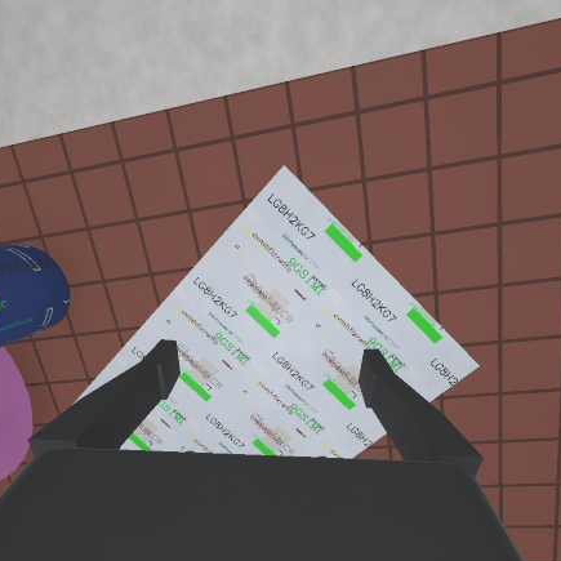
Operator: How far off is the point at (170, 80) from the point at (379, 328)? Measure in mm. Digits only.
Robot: 917
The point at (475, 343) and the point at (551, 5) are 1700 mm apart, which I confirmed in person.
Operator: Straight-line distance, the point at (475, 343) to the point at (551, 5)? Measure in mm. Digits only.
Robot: 1700
